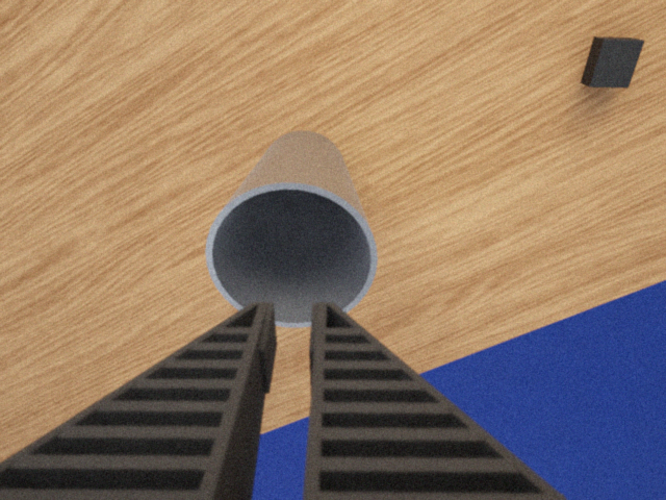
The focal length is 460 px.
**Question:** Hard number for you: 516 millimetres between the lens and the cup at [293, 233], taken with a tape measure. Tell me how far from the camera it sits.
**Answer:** 516 millimetres

